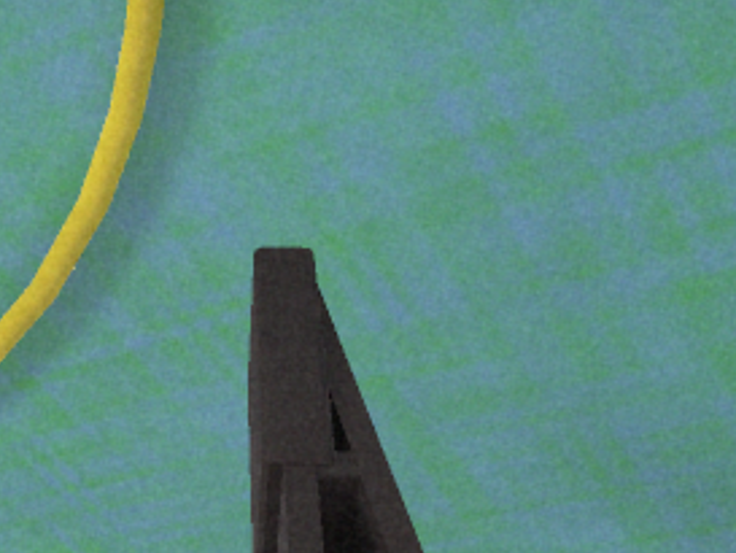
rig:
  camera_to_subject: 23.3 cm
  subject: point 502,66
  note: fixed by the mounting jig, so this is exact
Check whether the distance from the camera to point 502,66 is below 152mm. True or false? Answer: false
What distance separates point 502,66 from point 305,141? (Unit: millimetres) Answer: roughly 44mm
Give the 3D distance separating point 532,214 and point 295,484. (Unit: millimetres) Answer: roughly 138mm
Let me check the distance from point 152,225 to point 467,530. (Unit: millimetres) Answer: roughly 128mm
